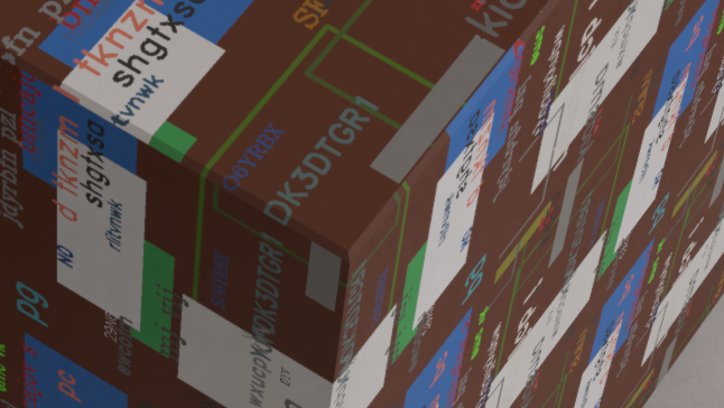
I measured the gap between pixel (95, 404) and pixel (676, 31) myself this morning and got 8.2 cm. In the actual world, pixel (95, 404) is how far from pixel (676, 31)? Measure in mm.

82 millimetres

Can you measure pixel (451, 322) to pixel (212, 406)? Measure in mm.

~30 millimetres

